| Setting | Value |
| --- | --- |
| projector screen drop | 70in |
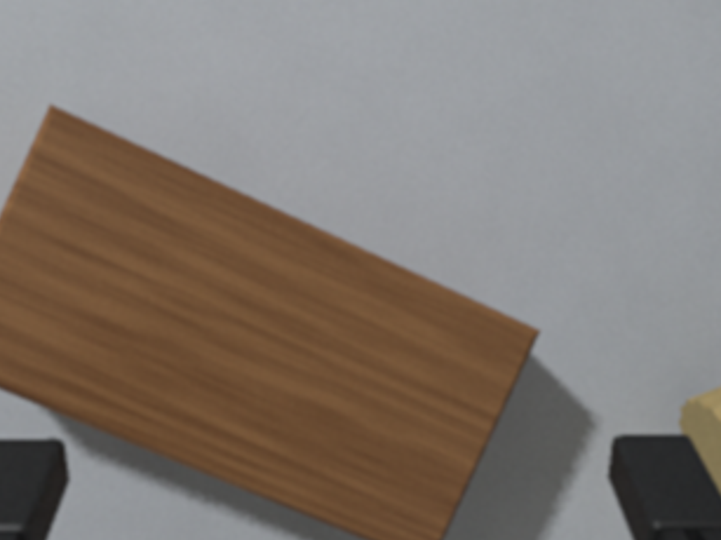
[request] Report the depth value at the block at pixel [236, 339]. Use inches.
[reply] 7in
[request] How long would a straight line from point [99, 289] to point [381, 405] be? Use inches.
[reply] 2in
